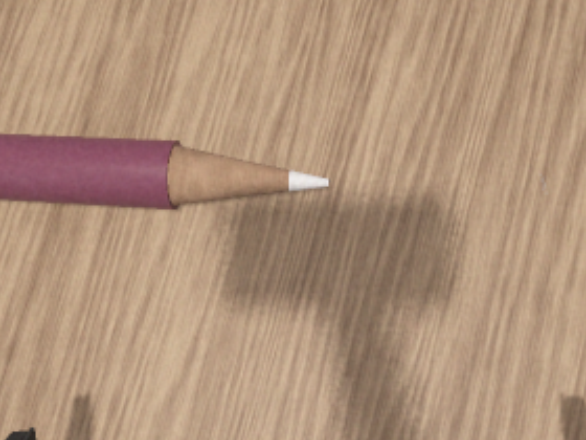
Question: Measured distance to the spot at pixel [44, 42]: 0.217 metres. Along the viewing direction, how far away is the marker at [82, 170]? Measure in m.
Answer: 0.185 metres

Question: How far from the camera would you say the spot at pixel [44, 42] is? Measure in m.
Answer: 0.217 metres

